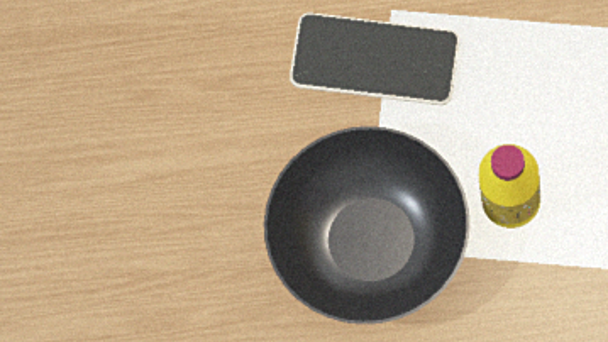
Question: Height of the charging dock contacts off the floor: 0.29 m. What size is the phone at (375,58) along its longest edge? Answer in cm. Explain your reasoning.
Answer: Depth ~ 291.1 cm
Edges: (295, 49), (454, 68)
Apparent size = sqrt((454 - 295)**2 + (68 - 49)**2) = 160 px
Focal length ~ 3120 px
Actual size = depth * apparent size / focal length = 291.1 * 160 / 3120 = 14.9 cm
